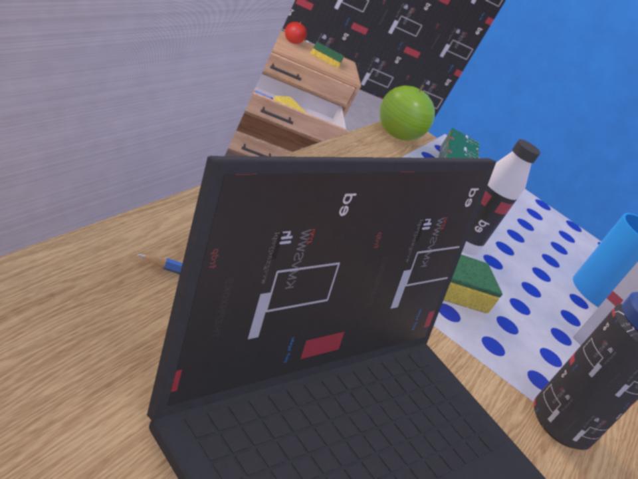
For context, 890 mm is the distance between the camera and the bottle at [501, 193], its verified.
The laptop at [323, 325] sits 591 mm from the camera.
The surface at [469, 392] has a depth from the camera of 712 mm.
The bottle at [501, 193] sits 890 mm from the camera.
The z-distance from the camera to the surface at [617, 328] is 657 mm.
